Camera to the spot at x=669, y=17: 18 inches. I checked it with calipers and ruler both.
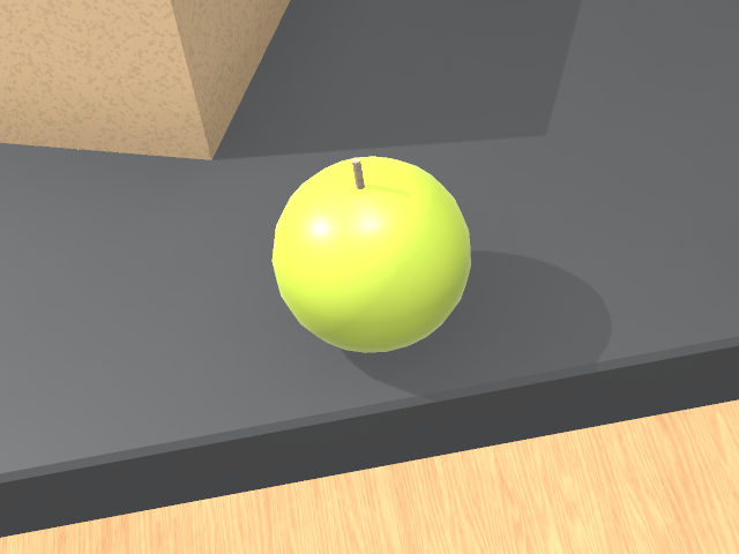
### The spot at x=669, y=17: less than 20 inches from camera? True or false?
true

